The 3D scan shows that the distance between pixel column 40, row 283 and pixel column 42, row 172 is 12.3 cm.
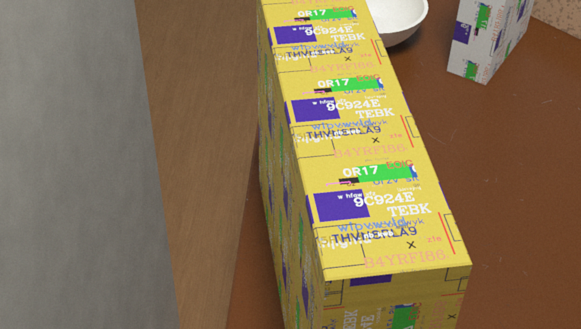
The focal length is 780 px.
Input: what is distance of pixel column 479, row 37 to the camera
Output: About 72.6 cm.
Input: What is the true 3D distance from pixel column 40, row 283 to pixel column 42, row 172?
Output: 12.3 cm.
